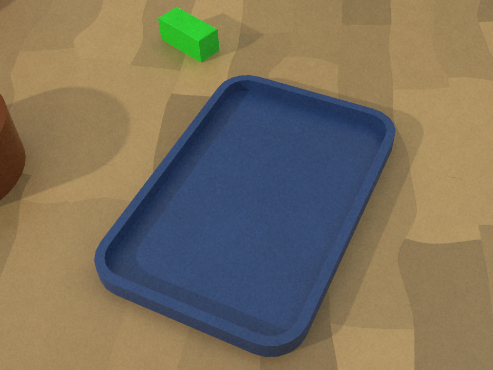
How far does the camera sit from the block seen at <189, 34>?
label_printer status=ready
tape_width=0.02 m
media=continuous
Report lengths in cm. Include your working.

Real span ≈ 3.2 cm
Edge pixels: (179, 49), (197, 18)
Span in the image = √((197 - 179)² + (49 - 18)²) = 36 px
Focal length ≈ 650 px
Distance from the camera = focal length × real span / span in the image = 650 × 3.2 / 36 = 57.8 cm
